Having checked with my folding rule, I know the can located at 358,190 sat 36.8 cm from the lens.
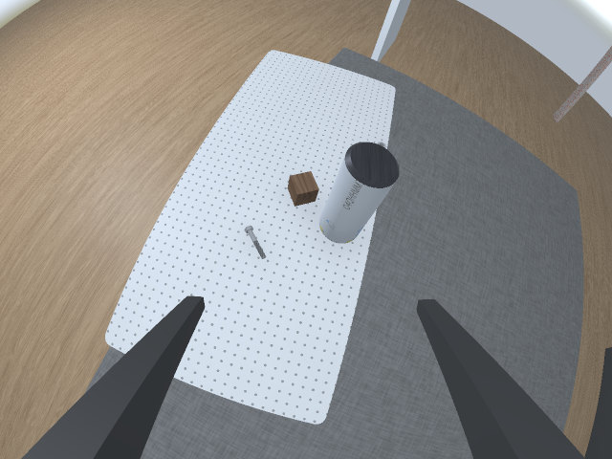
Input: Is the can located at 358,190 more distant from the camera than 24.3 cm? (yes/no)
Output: yes
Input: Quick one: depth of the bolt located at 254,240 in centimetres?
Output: 48.3 cm
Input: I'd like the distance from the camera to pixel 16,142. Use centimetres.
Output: 147.2 cm
